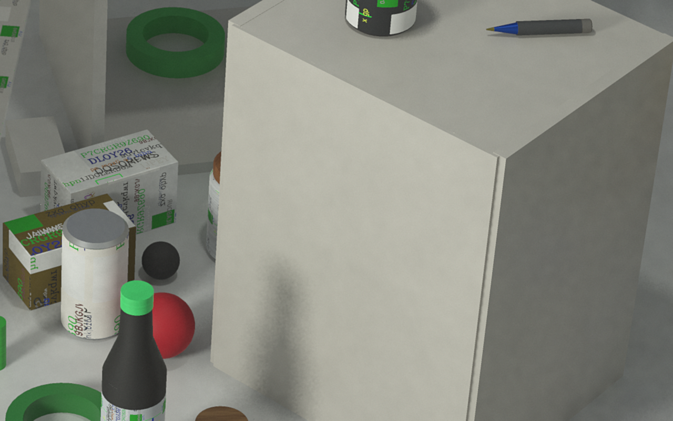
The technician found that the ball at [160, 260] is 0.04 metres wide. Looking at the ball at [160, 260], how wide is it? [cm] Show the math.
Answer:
Actual span = 4.0 cm (given)
No estimate is needed, so the answer is 4.0 cm.
